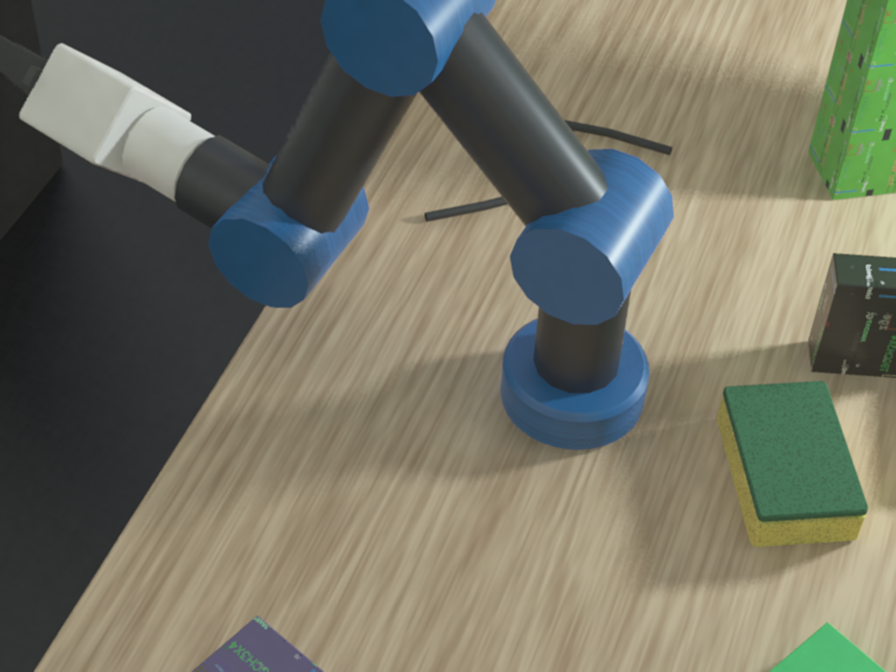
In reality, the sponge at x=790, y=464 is 71 millimeters wide.
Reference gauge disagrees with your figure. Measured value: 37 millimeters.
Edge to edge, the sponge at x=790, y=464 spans 37 millimeters.
